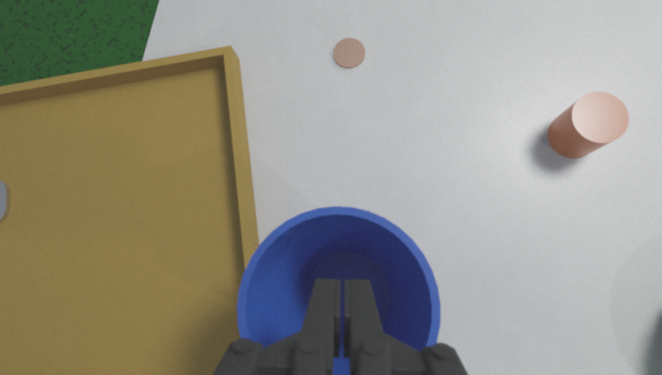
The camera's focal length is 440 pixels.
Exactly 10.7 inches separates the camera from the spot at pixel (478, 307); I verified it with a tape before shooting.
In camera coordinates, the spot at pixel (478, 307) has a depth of 10.7 inches.
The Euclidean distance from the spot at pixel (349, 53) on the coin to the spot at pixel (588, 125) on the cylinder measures 6.2 inches.
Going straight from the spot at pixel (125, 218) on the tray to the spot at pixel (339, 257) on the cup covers 5.9 inches.
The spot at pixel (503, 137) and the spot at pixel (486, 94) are 1.3 inches apart.
